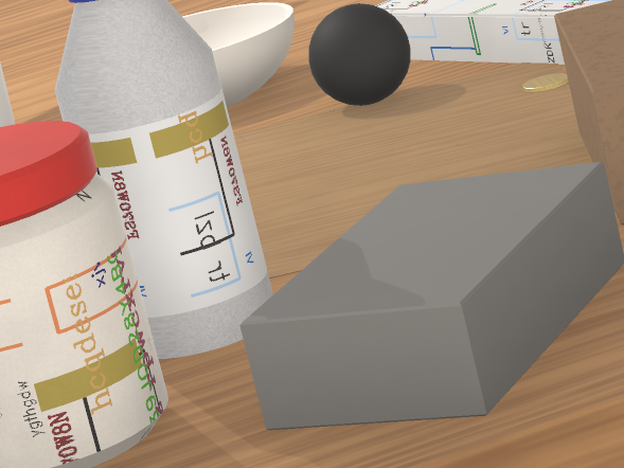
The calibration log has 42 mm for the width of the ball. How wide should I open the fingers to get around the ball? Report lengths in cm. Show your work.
True span: about 4.2 cm (given)
No estimate is needed, so the answer is 4.2 cm.
